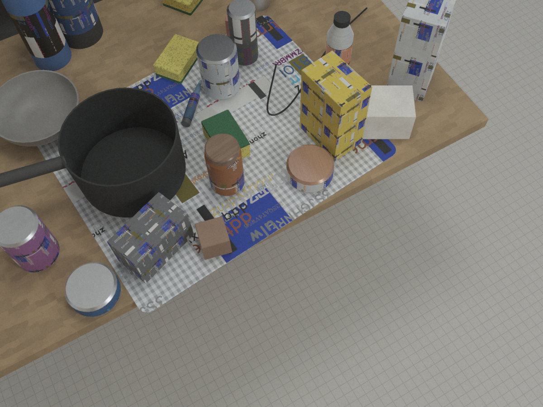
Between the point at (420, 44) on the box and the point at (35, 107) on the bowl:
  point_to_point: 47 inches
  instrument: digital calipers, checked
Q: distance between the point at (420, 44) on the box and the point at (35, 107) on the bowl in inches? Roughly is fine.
According to the information above, 47 inches.

